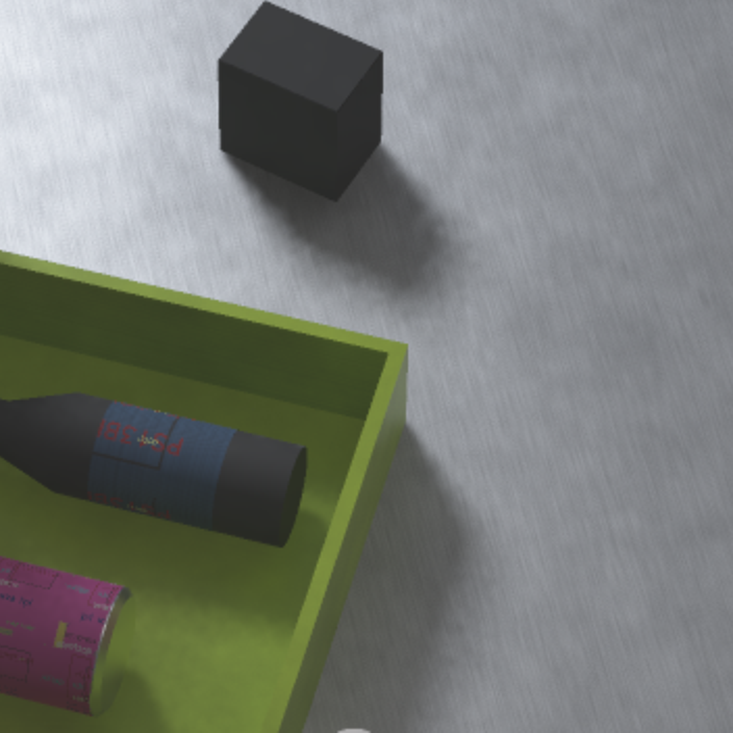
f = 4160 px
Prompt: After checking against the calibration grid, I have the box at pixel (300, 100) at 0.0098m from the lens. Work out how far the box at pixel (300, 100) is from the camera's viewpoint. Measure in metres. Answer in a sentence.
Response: I think there's been a mix-up: it looks like 2.53m, not 0.0098m.

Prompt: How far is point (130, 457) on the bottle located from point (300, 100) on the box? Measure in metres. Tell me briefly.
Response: Around 0.27m, point to point.

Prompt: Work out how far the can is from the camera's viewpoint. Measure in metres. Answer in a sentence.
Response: It's about 2.3m away.

